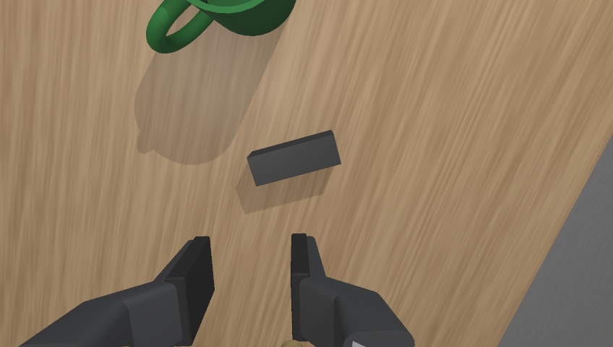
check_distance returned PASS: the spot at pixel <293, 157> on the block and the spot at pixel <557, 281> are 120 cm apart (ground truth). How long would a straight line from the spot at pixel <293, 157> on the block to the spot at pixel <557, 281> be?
120 cm
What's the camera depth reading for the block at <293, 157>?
~22.8 cm
